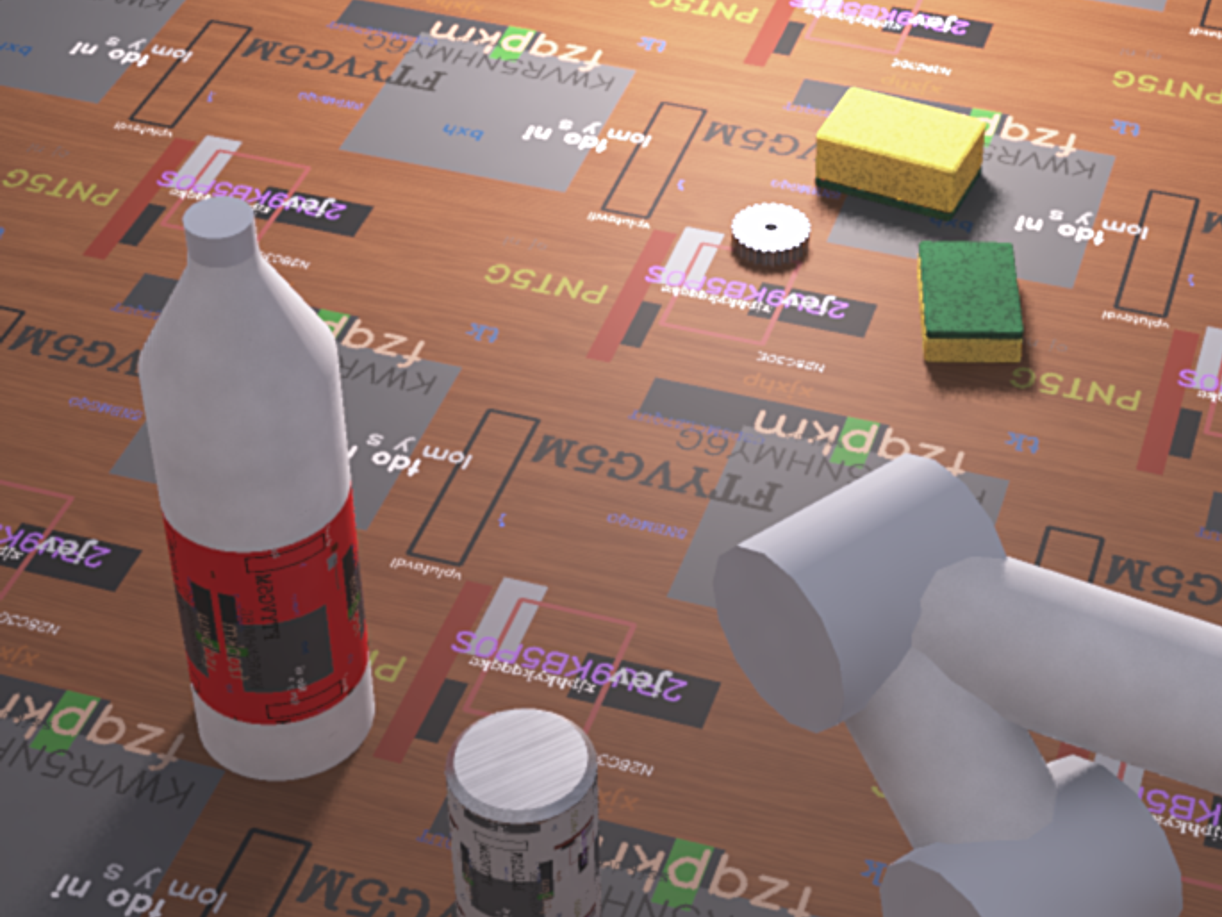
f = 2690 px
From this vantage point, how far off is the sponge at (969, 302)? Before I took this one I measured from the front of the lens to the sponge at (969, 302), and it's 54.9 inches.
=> 54.9 inches.
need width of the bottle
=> 3 inches.
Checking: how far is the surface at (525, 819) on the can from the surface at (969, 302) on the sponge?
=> 18.7 inches.
